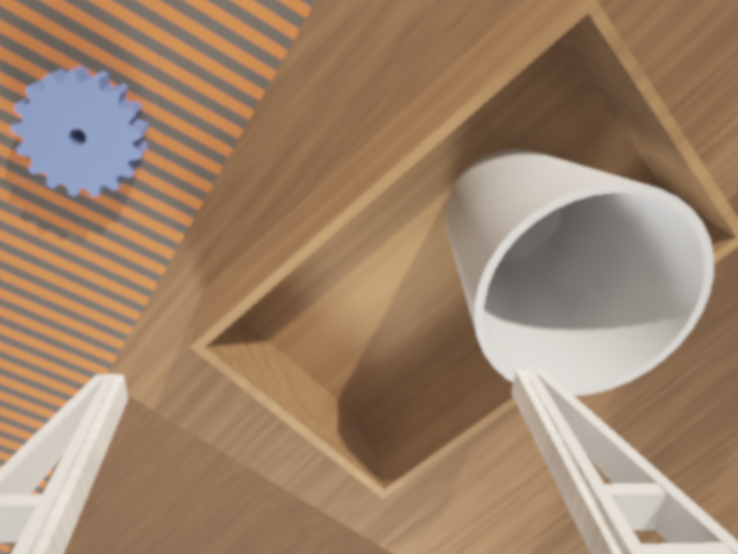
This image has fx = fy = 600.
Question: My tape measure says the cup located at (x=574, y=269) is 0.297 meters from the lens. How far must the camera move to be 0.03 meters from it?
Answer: 0.267 meters

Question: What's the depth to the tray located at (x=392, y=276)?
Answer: 0.32 meters

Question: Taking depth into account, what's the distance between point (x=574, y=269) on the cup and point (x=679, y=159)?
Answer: 0.065 meters

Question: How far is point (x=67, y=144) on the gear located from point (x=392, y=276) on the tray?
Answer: 0.169 meters

